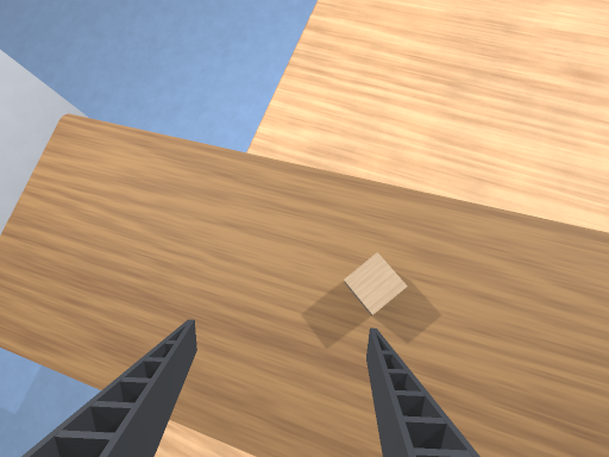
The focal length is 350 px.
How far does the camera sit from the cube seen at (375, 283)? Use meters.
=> 0.259 m
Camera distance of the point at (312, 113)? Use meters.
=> 0.344 m
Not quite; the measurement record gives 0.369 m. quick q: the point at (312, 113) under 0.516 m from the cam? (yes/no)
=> yes
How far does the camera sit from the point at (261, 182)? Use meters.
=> 0.356 m
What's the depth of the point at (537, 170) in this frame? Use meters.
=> 0.318 m
